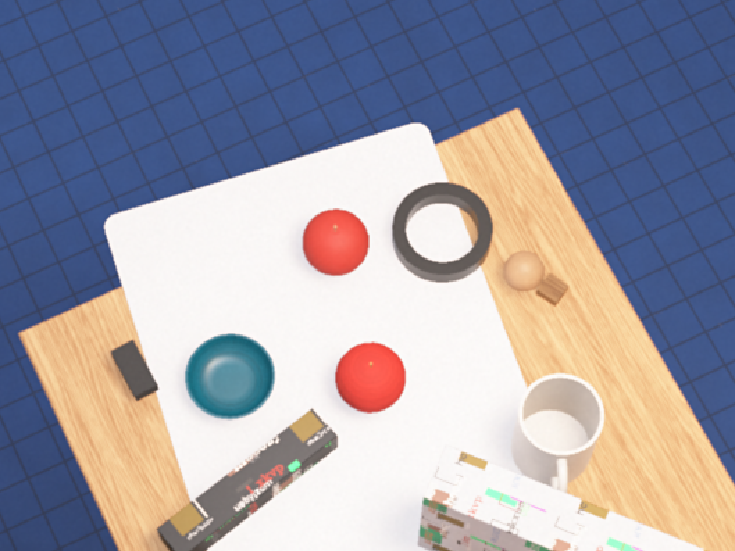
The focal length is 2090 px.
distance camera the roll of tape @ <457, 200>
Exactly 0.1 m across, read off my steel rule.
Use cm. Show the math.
Actual size ≈ 10.0 cm (as stated)
Endpoints: (392, 232), (492, 232)
Size in the image = 492 − 392 = 100 px
Distance from the camera = focal length × actual size ÷ size in the image = 2090 × 10.0 ÷ 100 = 209.0 cm
